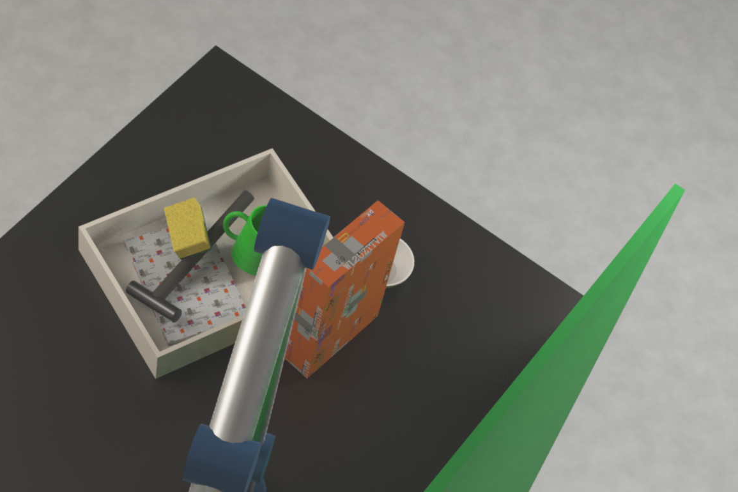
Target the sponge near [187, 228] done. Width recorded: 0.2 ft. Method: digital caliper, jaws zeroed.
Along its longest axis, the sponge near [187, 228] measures 0.3 ft.
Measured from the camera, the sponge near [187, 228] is 9 ft away.
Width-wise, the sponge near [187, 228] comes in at 0.2 ft.
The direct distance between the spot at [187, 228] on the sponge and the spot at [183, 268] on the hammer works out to 0.2 ft.
